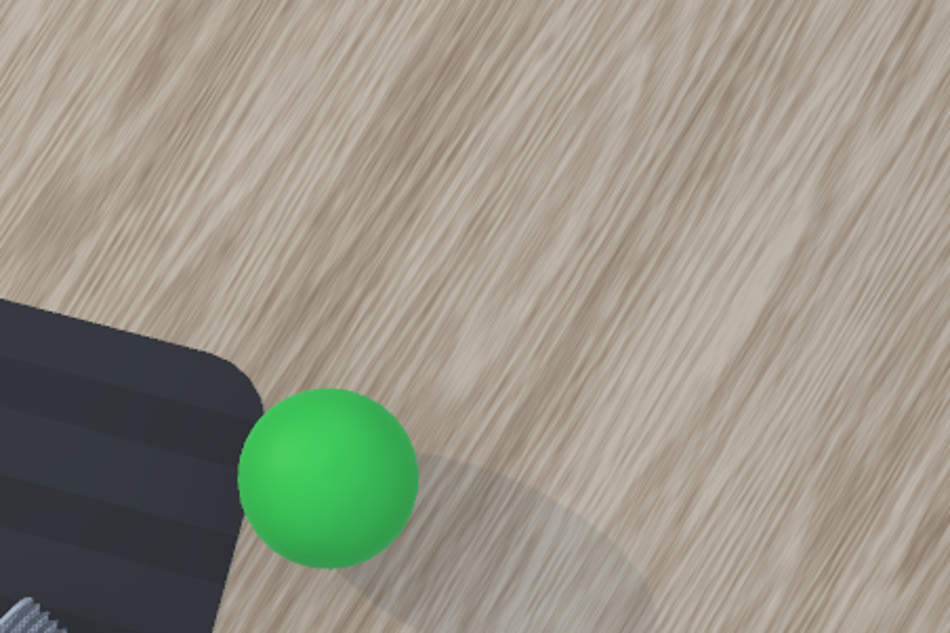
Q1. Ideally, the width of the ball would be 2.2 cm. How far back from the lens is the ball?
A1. About 61.2 cm.

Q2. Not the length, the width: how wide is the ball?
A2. About 3.9 cm.

